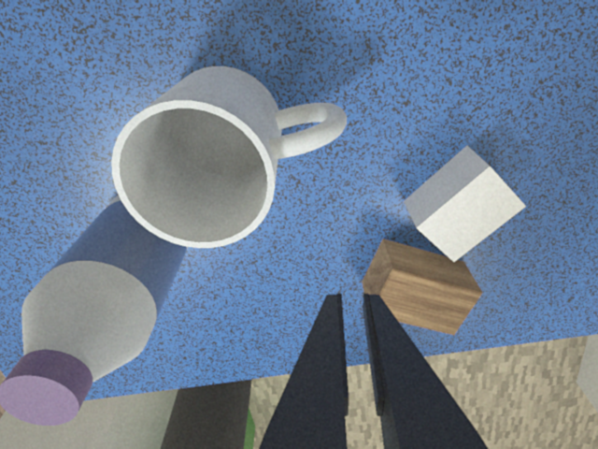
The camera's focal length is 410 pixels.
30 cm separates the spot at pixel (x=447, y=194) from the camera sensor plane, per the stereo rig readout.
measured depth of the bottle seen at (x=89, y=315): 22.8 cm
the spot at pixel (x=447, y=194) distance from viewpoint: 30 cm
